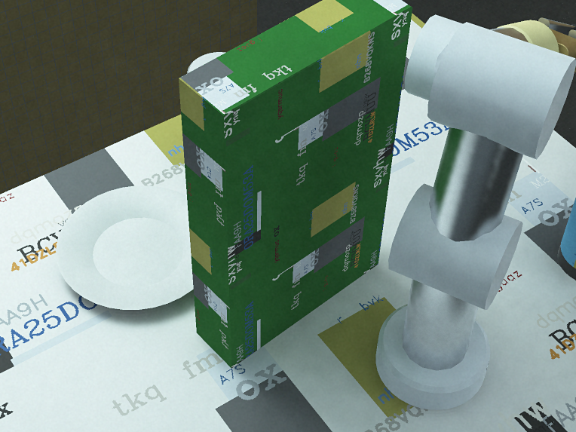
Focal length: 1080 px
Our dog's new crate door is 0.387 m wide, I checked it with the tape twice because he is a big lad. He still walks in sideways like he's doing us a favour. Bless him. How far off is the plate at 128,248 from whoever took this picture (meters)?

1.064 m.

